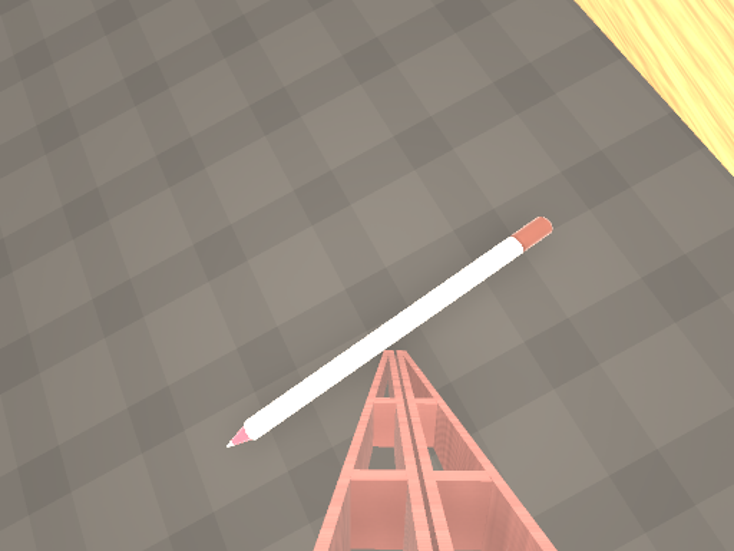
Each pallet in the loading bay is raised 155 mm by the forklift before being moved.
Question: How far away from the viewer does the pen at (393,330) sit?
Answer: 103 mm

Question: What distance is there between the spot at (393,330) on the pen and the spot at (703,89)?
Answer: 152 mm

